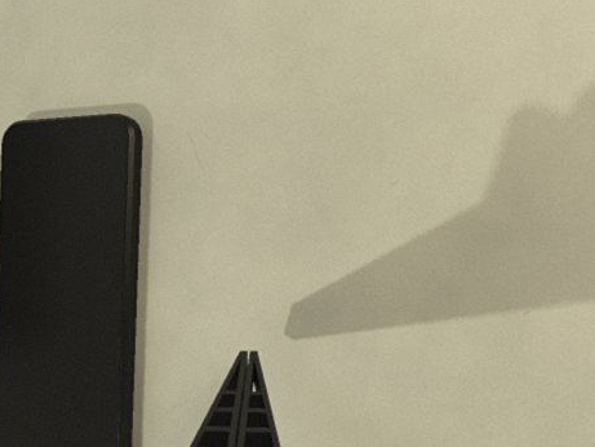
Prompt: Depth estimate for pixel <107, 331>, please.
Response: Around 207 mm

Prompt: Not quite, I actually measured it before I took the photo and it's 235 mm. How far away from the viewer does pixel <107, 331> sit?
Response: 235 mm

